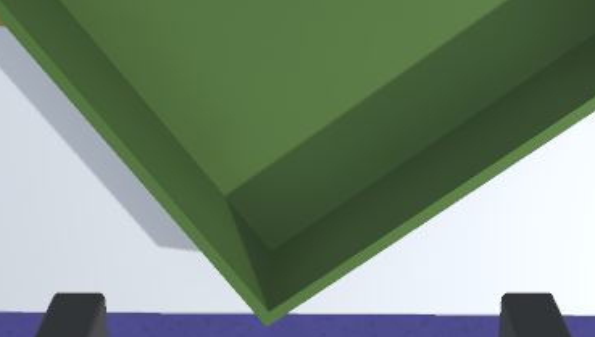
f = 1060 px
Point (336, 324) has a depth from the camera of 1.355 meters.
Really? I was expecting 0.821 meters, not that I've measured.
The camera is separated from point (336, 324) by 1.355 meters.
